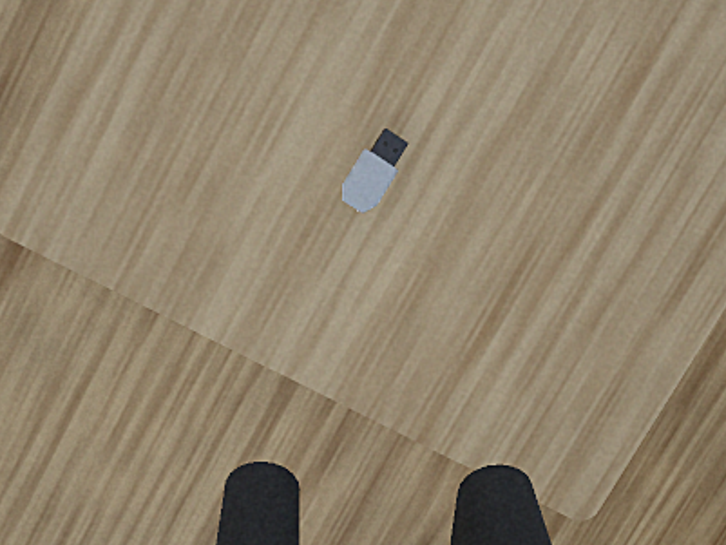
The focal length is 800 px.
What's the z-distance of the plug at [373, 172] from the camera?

13.5 inches

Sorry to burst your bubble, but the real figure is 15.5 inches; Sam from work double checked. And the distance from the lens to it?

15.5 inches

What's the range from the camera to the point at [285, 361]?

16.1 inches

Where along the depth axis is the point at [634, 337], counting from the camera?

17.5 inches

